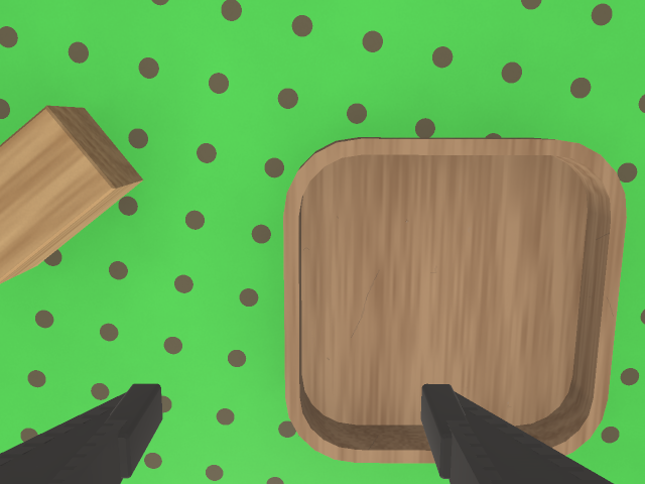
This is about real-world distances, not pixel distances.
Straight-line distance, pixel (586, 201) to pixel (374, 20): 4.1 inches.
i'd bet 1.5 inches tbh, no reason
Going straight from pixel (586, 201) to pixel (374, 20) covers 4.1 inches.
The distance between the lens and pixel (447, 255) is 9.2 inches.
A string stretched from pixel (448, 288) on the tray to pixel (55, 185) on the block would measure 5.8 inches.
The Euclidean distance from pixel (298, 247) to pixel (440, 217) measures 2.3 inches.
